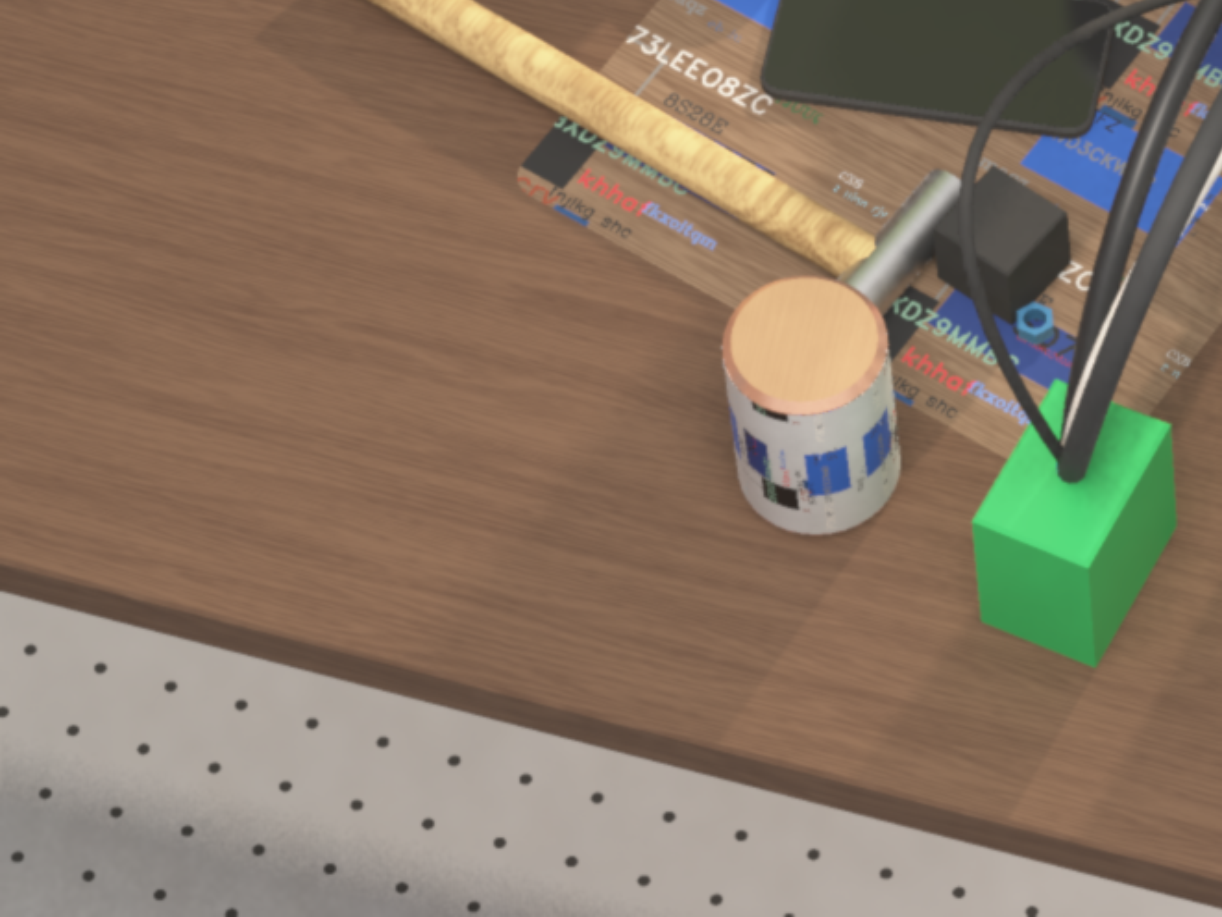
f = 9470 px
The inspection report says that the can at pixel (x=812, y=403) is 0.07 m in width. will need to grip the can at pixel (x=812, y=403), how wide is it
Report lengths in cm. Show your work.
Real size ≈ 7.0 cm (as stated)
Answer: 7.0 cm
